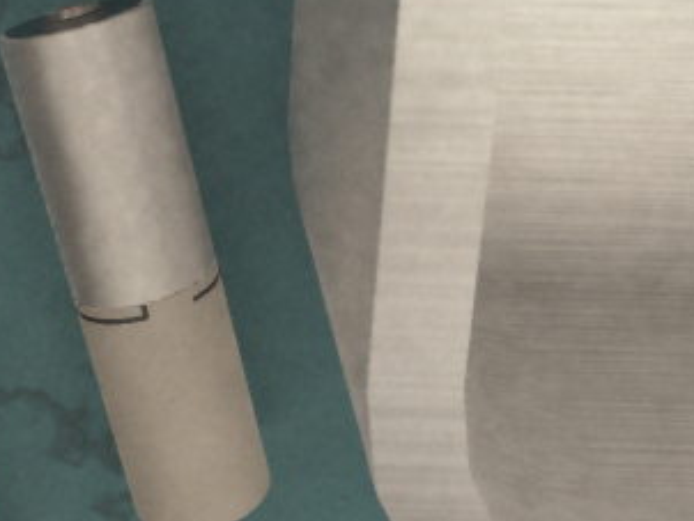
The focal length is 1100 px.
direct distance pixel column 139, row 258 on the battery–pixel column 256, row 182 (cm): 2
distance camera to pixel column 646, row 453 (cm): 11
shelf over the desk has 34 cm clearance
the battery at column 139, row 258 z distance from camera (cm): 12
